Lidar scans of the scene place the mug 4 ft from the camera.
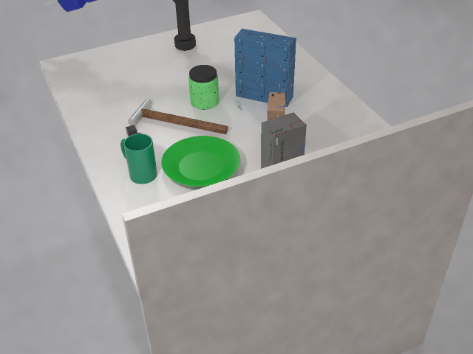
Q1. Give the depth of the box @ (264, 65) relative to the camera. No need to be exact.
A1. 5 ft.

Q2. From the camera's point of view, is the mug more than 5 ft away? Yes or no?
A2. No.

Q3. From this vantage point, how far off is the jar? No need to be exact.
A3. 5 ft.

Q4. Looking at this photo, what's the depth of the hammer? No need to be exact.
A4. 5 ft.

